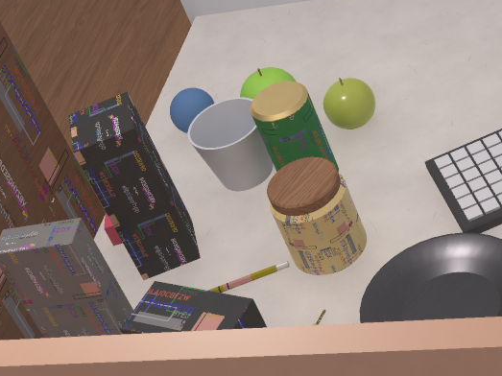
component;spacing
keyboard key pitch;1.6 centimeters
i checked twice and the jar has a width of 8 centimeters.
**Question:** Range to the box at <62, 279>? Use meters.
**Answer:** About 1.45m

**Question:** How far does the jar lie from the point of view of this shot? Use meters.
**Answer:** About 1.44m

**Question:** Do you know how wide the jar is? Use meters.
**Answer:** 0.08m

